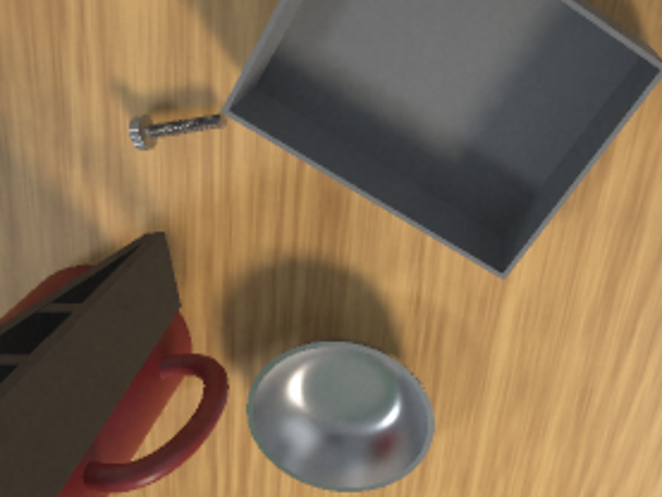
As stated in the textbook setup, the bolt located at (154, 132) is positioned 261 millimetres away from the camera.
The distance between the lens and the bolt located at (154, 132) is 261 millimetres.
